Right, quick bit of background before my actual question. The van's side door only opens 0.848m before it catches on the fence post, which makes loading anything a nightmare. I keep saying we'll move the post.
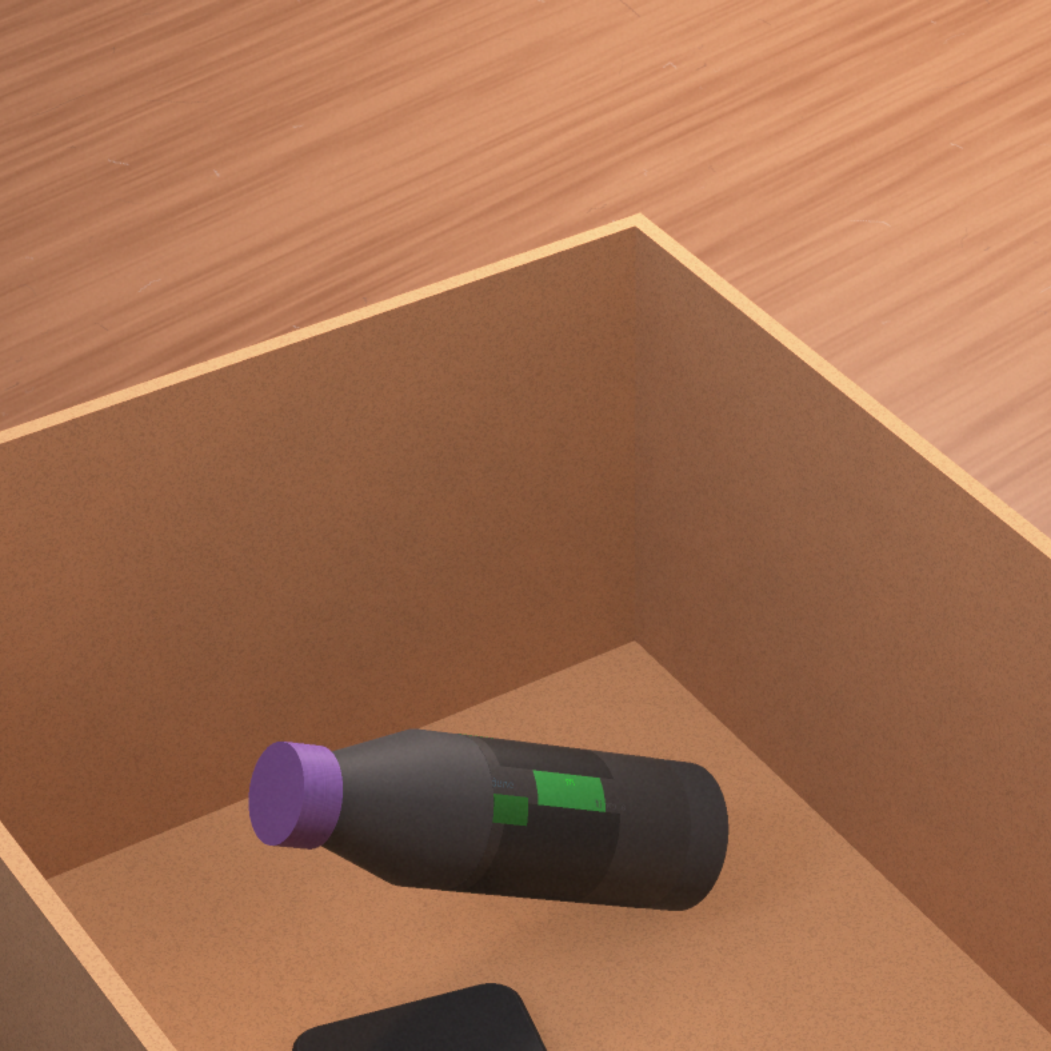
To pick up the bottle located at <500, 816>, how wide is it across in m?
It measures about 0.045m.
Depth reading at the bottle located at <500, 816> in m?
Around 1.02m.
